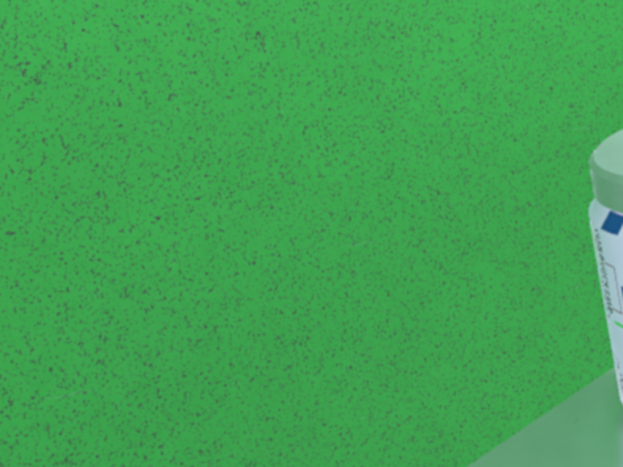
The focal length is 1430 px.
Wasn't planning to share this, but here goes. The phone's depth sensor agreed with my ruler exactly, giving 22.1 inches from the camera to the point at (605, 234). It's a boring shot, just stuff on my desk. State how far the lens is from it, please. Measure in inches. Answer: 22.1 inches
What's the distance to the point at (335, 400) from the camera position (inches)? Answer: 31.1 inches
